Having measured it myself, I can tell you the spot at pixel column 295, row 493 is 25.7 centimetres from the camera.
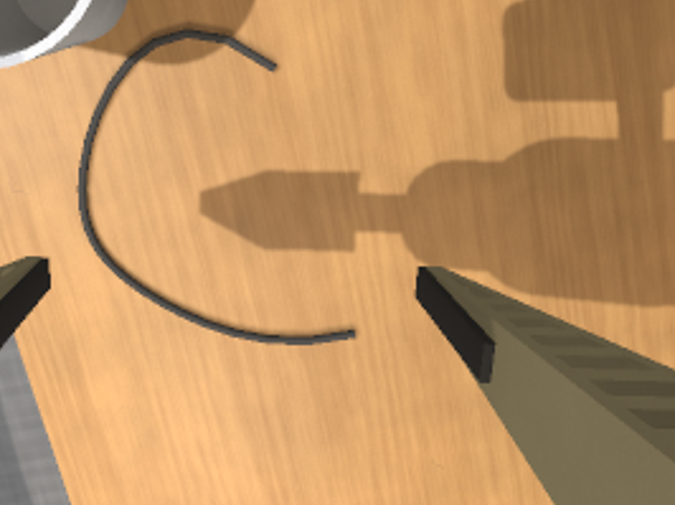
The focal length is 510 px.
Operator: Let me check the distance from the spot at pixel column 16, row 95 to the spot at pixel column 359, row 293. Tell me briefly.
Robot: Straight line: 16.3 centimetres.
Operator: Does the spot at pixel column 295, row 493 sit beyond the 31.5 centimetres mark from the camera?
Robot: Nope.
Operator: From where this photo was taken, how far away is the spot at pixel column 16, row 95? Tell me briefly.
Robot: The depth is 17.1 centimetres.
